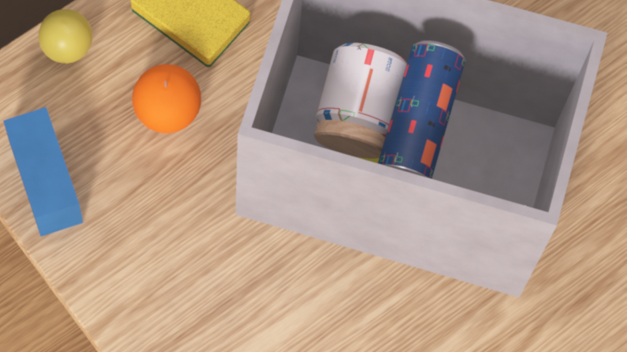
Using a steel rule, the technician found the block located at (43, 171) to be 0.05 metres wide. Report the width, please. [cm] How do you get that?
Real size ~ 5.0 cm (from the question)
There's nothing to calculate: the width is 5.0 cm.
